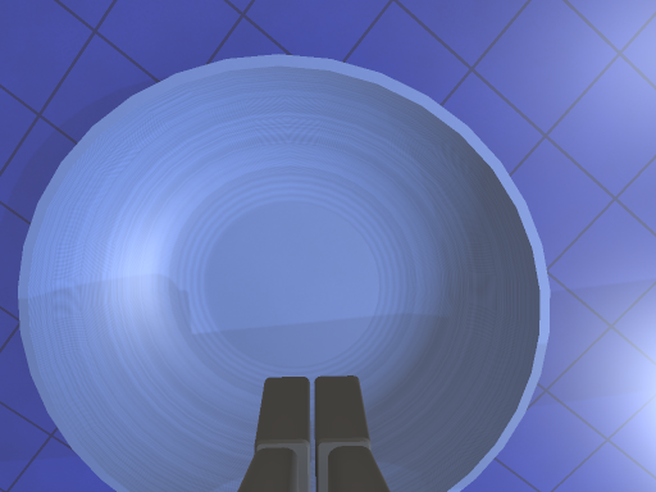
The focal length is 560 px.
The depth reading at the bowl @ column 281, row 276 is 21 cm.
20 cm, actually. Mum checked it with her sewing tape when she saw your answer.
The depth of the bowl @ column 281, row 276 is 20 cm.
